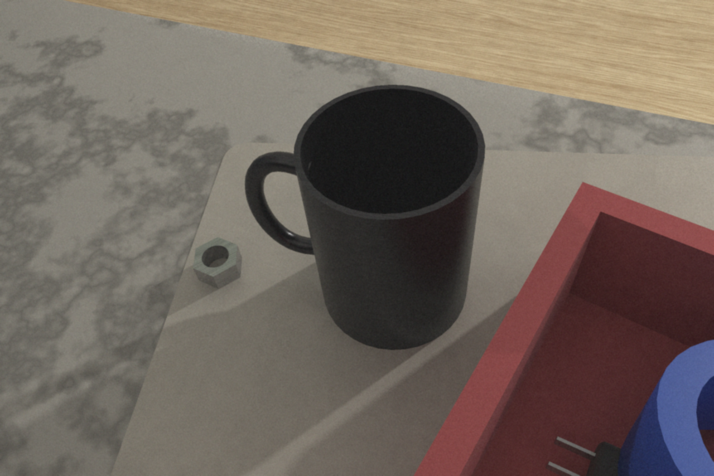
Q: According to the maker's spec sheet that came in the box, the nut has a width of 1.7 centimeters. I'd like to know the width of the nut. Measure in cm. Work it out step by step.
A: Real size ~ 1.7 cm (as stated)
There's nothing to calculate: the width is 1.7 cm.
